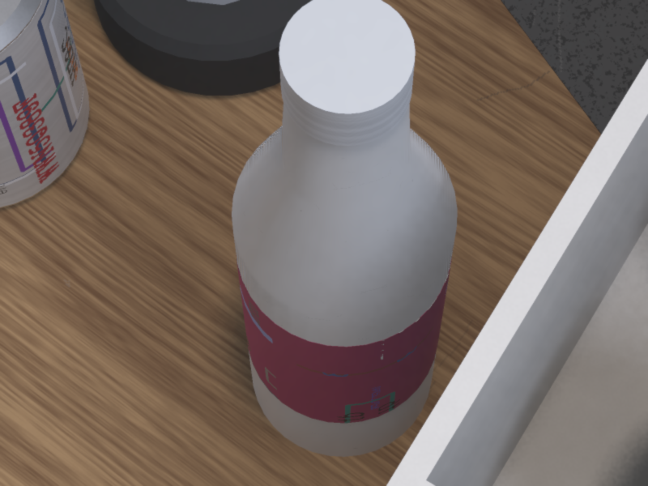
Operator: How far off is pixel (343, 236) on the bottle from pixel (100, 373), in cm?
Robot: ~19 cm
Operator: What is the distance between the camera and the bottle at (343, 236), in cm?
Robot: ~47 cm
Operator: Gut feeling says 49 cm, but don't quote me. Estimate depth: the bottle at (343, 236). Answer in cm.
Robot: ~47 cm
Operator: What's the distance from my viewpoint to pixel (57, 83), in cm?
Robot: ~61 cm
